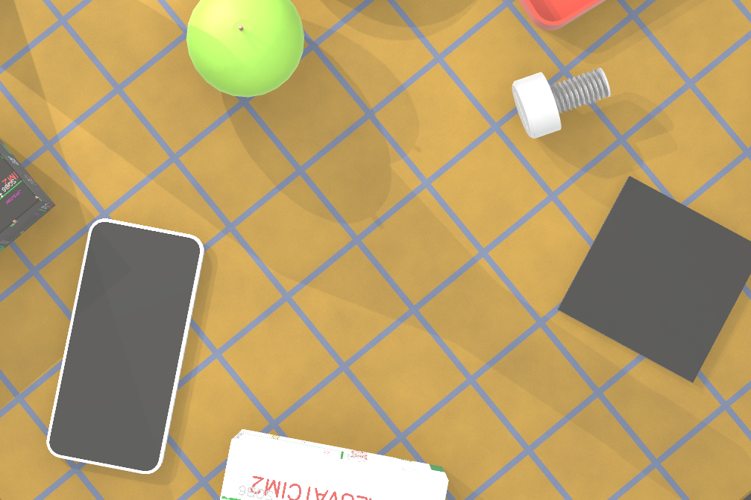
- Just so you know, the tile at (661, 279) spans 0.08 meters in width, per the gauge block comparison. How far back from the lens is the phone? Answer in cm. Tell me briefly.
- It's 84 centimeters away.
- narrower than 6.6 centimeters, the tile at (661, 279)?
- No.
